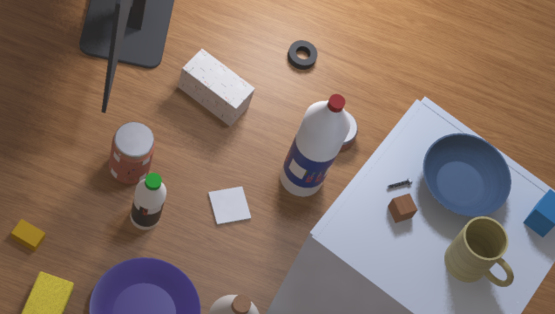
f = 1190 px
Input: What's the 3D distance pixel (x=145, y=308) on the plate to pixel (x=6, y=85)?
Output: 0.53 metres.
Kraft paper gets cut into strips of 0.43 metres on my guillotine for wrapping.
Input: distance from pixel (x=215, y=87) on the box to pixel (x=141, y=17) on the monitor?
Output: 0.22 metres.
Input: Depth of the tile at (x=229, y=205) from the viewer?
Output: 2.33 metres.
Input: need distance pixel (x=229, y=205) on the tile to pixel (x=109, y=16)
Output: 0.48 metres.
